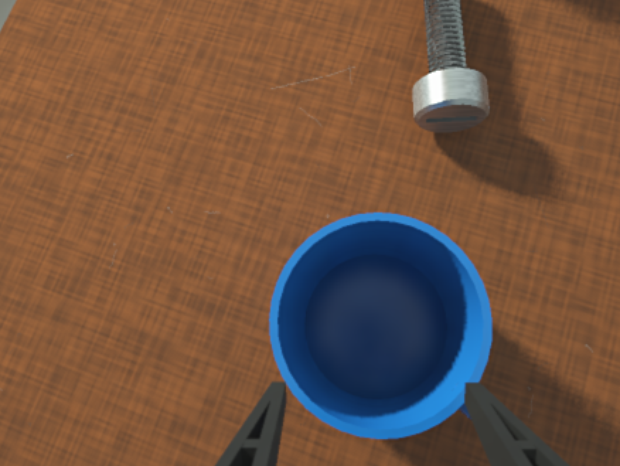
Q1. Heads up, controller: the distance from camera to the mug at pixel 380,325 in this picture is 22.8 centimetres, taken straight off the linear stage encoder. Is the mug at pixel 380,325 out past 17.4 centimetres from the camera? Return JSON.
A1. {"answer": true}

